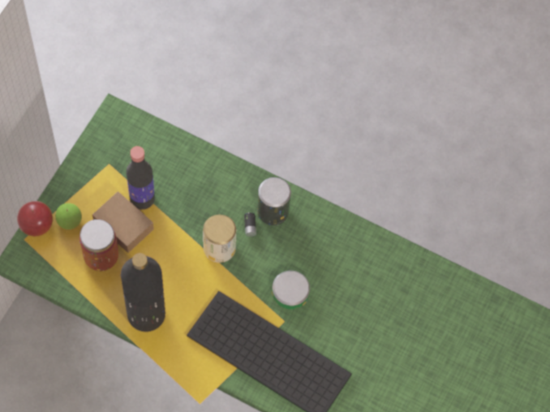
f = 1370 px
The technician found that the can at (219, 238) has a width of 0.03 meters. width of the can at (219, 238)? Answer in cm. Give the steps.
Real size ≈ 3.0 cm (from the question)
Answer: 3.0 cm
